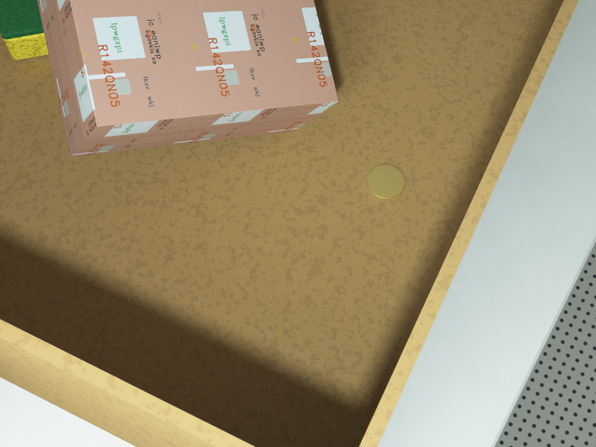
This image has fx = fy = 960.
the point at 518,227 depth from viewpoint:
62.5 cm.
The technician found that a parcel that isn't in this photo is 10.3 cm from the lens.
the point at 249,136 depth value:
63.1 cm.
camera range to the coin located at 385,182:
63.1 cm.
